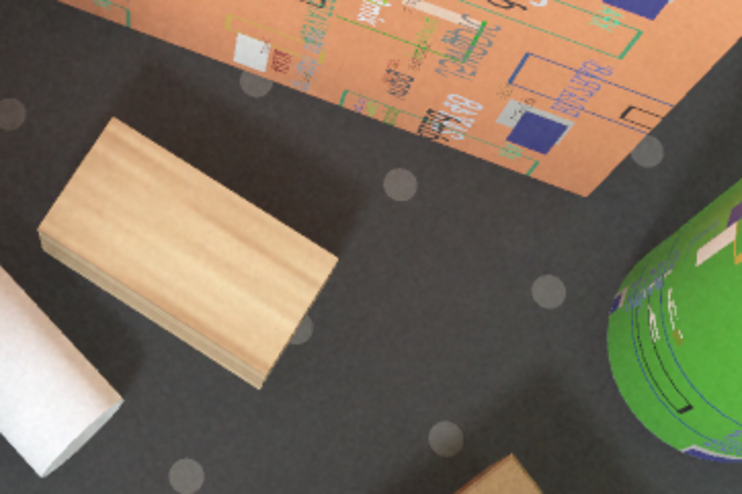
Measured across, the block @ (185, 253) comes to 3.3 cm.
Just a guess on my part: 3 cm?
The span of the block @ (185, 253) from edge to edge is 3.3 cm.
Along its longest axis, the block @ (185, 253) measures 6 cm.
